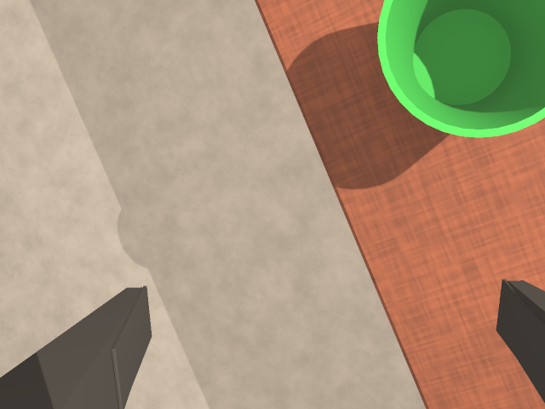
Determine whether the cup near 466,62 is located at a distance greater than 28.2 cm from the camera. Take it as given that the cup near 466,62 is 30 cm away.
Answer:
yes
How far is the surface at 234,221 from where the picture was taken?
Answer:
131.8 cm
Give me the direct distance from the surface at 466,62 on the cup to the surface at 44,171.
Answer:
132.4 cm
